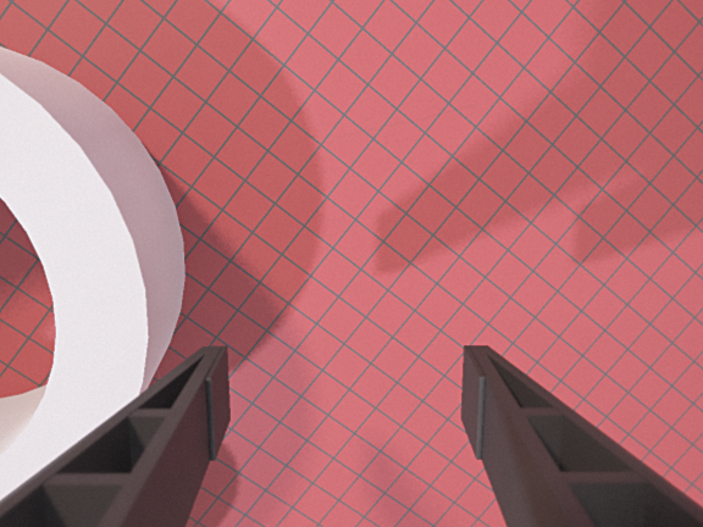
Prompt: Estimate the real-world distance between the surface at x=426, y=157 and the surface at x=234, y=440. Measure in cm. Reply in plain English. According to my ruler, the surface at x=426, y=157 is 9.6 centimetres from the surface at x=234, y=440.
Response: The Euclidean distance from the surface at x=426, y=157 to the surface at x=234, y=440 measures 9.6 centimetres.

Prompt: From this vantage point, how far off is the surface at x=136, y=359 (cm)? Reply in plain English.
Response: Along the camera's viewing axis, the surface at x=136, y=359 is 12.4 centimetres out.

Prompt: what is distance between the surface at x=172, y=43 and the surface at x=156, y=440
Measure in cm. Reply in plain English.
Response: A straight line from the surface at x=172, y=43 to the surface at x=156, y=440 would be 10.8 centimetres long.

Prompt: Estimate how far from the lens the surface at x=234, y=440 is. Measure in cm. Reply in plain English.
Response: The camera sees the surface at x=234, y=440 at a depth of 18.2 centimetres.

